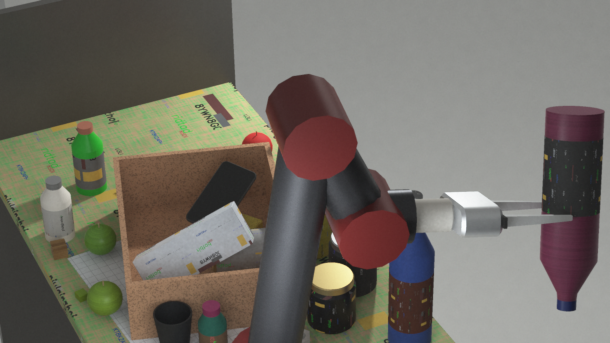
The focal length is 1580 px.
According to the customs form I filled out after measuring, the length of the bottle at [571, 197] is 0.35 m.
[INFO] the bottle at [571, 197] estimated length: 0.35 m.
